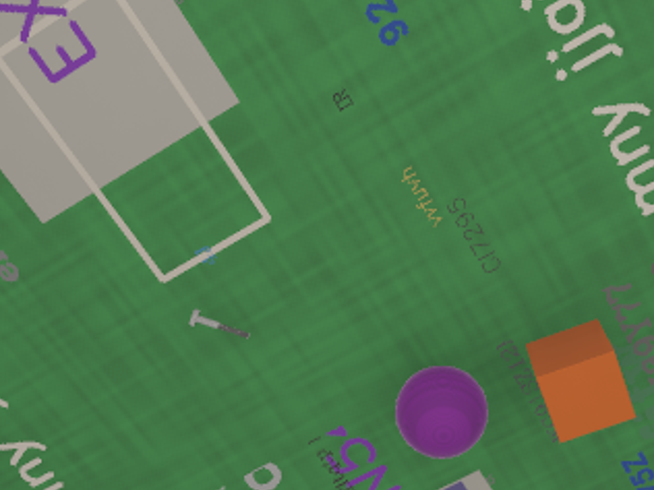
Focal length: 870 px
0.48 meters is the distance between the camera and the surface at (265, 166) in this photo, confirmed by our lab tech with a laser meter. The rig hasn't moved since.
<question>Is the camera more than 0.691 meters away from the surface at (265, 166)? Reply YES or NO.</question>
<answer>NO</answer>
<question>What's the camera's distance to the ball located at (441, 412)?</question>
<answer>~0.464 meters</answer>
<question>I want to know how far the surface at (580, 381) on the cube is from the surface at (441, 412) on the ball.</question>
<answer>~0.077 meters</answer>
